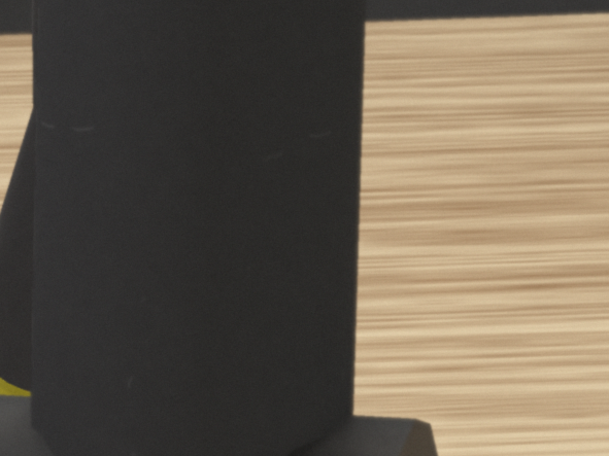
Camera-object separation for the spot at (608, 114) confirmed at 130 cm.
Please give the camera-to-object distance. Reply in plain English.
In camera coordinates, the spot at (608, 114) has a depth of 130 cm.
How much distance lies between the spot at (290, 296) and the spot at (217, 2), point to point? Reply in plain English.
A string stretched from the spot at (290, 296) to the spot at (217, 2) would measure 4.4 cm.
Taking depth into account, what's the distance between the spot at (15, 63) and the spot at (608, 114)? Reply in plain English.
The segment joining the spot at (15, 63) and the spot at (608, 114) has a length of 26.1 cm.
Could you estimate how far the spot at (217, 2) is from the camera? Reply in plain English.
The camera sees the spot at (217, 2) at a depth of 46.2 cm.
